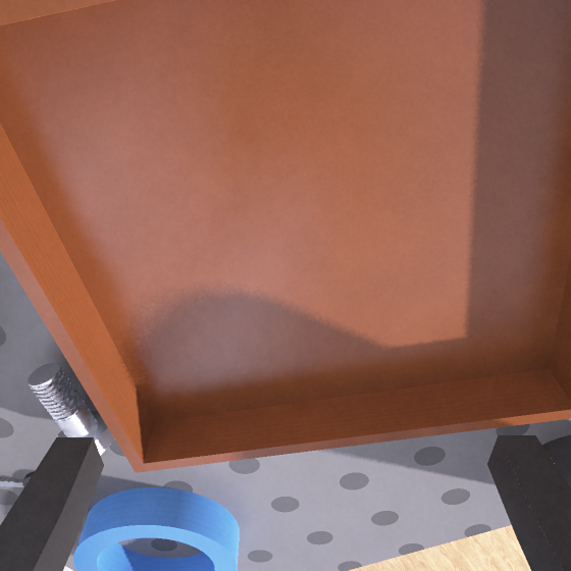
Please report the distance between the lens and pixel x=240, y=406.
24.8 centimetres.
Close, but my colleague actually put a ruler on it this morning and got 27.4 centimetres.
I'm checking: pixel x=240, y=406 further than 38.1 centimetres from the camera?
No.
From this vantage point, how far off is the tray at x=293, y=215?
20.5 centimetres.
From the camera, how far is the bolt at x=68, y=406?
24.9 centimetres.
